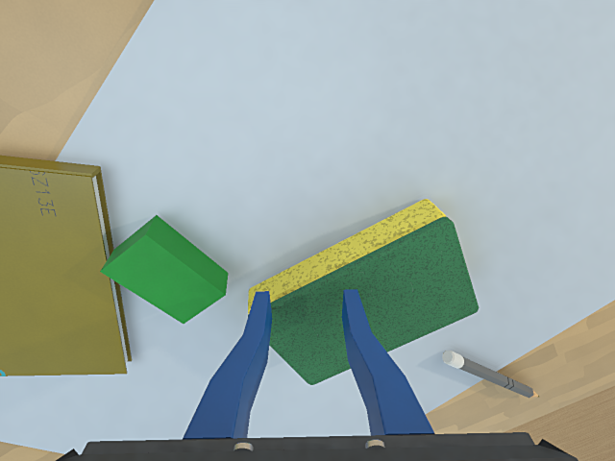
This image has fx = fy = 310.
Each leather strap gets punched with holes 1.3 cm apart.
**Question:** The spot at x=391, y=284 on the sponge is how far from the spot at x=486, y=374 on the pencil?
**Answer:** 15.9 cm

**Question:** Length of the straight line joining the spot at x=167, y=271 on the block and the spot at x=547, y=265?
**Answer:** 22.8 cm

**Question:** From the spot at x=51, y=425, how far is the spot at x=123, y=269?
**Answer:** 17.3 cm

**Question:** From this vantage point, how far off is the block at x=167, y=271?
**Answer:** 14.3 cm

